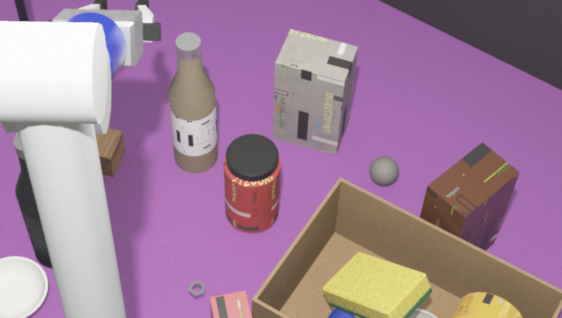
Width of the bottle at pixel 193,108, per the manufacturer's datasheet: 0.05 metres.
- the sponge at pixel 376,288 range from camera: 1 metre
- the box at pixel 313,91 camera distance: 1.12 metres
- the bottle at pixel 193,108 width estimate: 0.05 metres
